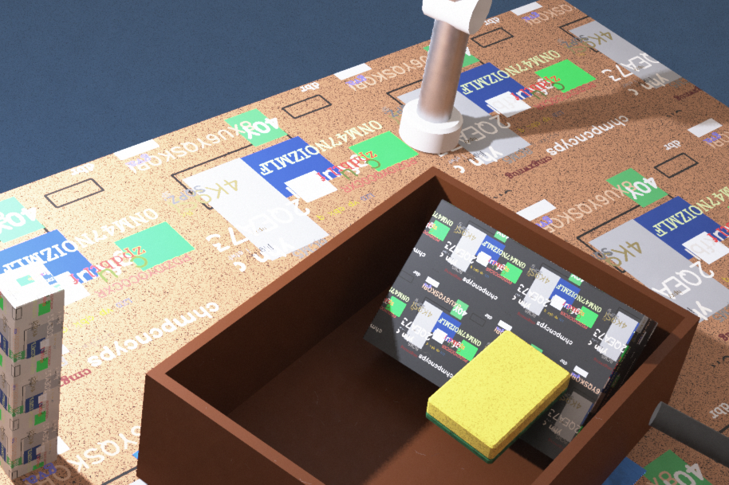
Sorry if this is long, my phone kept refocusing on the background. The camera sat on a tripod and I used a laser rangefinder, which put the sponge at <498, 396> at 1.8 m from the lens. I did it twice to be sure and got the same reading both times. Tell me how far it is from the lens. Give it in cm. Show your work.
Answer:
Depth = 180.0 cm (as stated)
There's nothing to calculate: the depth is 180.0 cm.
